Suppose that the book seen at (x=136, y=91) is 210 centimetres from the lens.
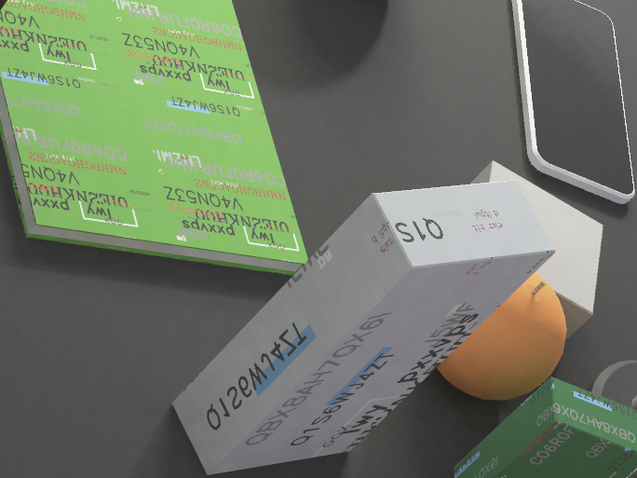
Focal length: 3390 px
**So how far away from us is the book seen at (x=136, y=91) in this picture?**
210 centimetres

